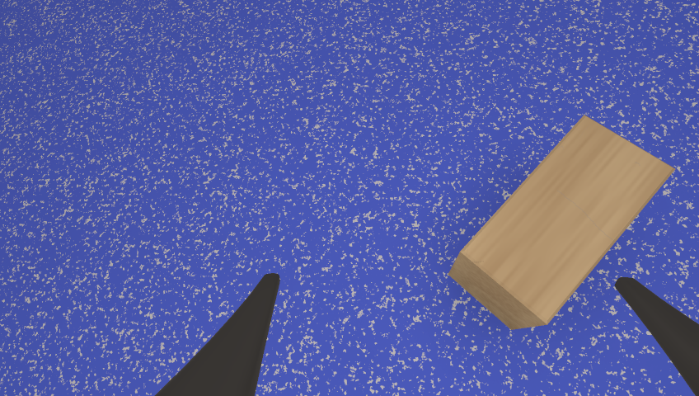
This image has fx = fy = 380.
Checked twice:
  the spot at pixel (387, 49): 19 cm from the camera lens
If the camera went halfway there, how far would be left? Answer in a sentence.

Going by the figure you gave, it's 9.5 cm.

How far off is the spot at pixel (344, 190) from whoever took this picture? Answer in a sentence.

The camera is 16.6 cm from the spot at pixel (344, 190).

